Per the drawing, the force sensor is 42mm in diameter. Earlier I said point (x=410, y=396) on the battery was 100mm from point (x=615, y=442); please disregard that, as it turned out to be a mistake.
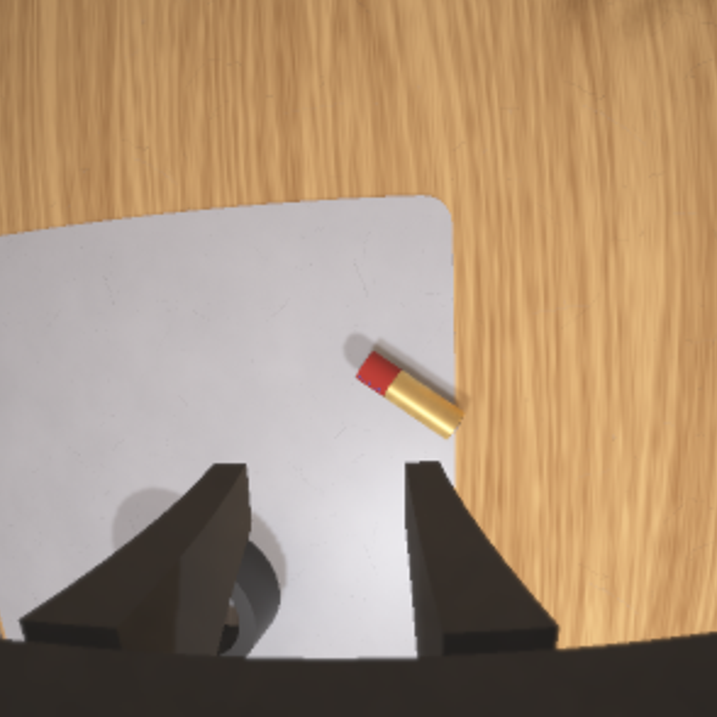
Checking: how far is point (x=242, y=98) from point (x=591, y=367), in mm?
288mm

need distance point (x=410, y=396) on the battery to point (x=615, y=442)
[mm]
134mm

